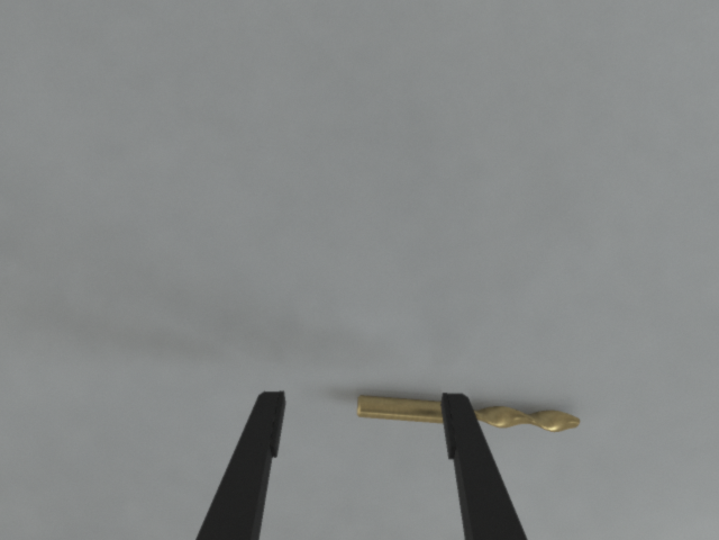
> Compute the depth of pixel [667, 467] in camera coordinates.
The range from the camera to pixel [667, 467] is 6.4 inches.
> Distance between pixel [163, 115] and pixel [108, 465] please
Pixel [163, 115] and pixel [108, 465] are 5.1 inches apart.
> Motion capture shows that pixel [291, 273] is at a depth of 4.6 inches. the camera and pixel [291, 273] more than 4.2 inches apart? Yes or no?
Yes.
